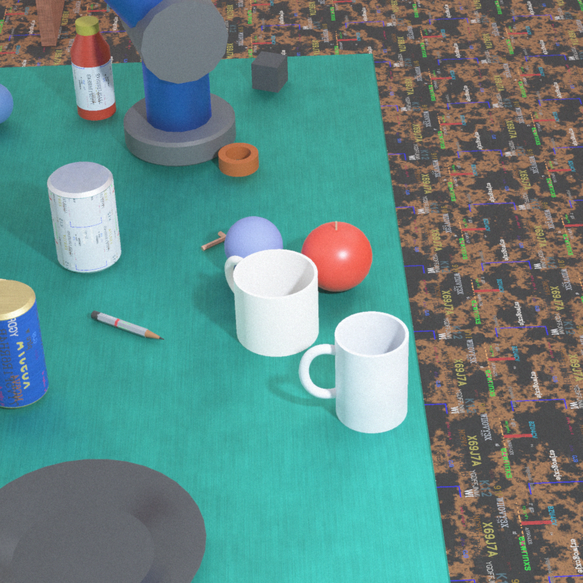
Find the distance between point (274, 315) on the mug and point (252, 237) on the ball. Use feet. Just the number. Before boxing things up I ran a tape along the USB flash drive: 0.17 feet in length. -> 0.5
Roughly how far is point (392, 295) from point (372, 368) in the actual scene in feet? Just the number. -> 0.8
